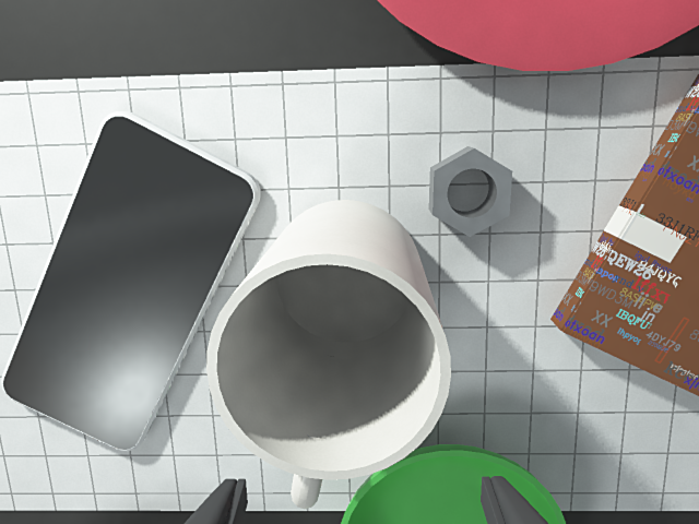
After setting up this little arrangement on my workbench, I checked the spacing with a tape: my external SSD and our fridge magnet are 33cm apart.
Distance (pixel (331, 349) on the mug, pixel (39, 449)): 17cm
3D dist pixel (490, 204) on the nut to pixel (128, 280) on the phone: 17cm
